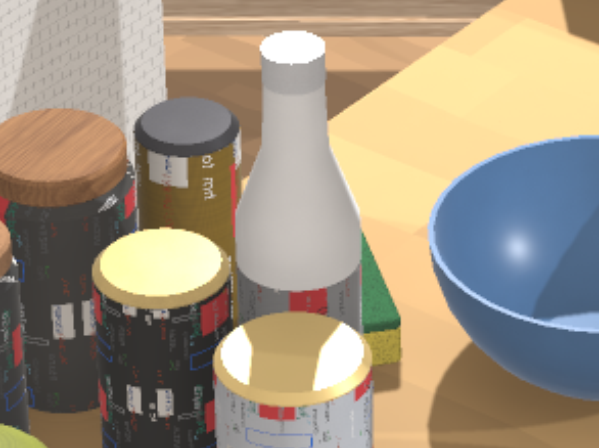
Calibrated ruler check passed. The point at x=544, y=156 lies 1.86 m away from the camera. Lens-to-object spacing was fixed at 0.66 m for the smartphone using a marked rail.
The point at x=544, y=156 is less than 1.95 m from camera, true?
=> Yes
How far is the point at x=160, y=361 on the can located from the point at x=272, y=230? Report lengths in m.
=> 0.08
